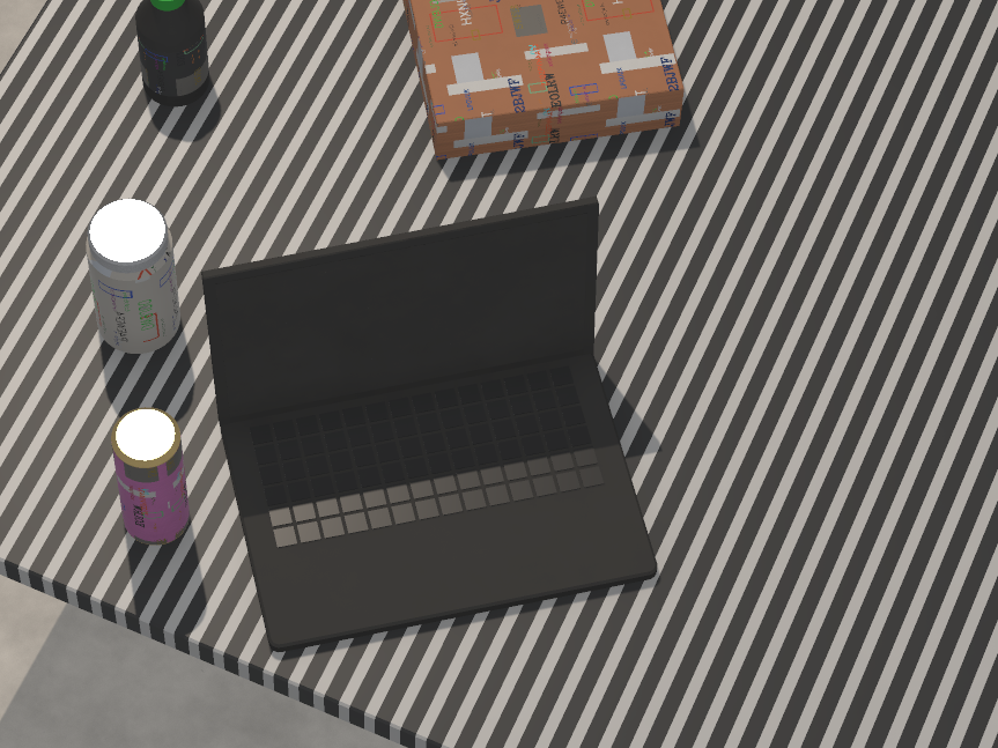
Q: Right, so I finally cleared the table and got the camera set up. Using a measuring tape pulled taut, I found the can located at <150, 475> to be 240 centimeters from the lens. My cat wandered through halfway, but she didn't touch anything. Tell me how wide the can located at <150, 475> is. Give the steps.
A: Depth ≈ 240.0 cm, as given
Edge pixels: (116, 481), (184, 471)
Size in the image = sqrt((184 - 116)^2 + (481 - 471)^2) = 69 px
Focal length ≈ 3210 px
Physical size = depth * size in the image / focal length = 240.0 * 69 / 3210 = 5.2 cm
